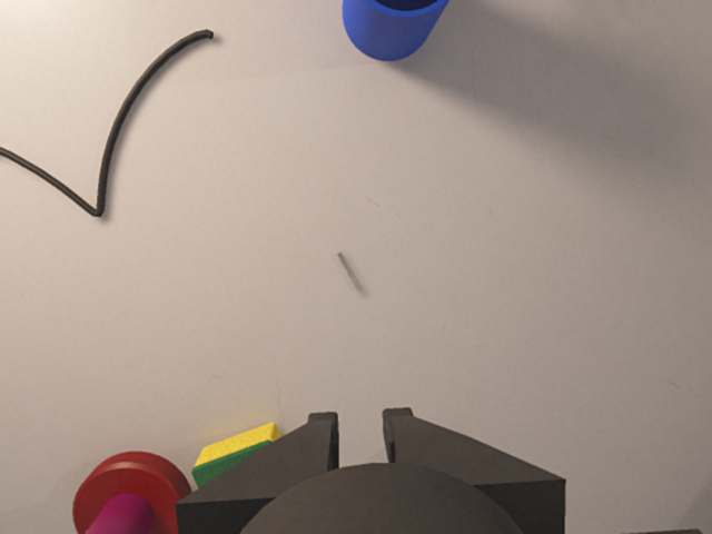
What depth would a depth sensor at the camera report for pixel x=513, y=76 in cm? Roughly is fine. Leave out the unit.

38

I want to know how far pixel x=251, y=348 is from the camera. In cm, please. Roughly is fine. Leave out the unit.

40

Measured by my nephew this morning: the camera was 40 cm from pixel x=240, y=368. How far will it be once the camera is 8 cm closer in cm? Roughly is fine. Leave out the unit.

32

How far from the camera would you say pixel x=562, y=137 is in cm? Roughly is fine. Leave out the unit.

38

